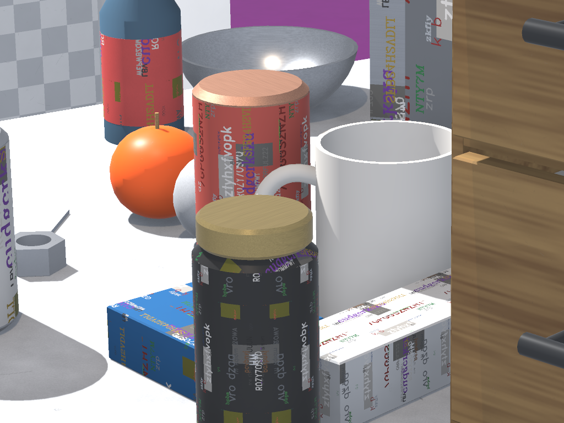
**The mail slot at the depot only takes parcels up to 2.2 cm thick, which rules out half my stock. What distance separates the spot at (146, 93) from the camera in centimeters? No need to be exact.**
~162 cm

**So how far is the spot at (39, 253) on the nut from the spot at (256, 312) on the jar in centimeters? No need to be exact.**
~31 cm

